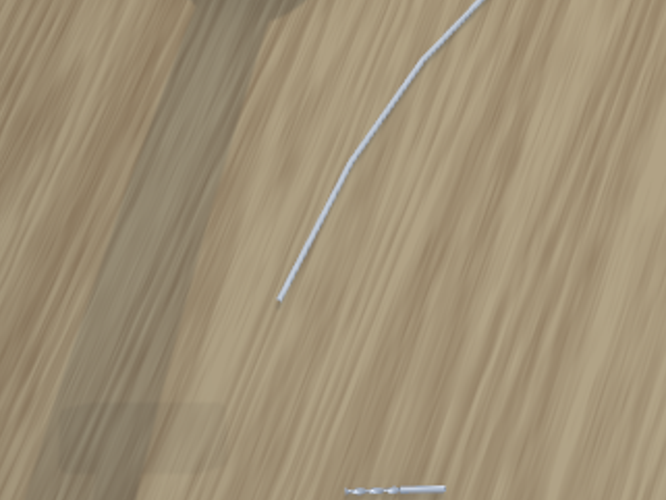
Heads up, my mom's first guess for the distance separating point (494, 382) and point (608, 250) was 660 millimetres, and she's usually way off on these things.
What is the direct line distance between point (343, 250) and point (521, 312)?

100 millimetres.

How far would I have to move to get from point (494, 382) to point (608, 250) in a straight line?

91 millimetres.

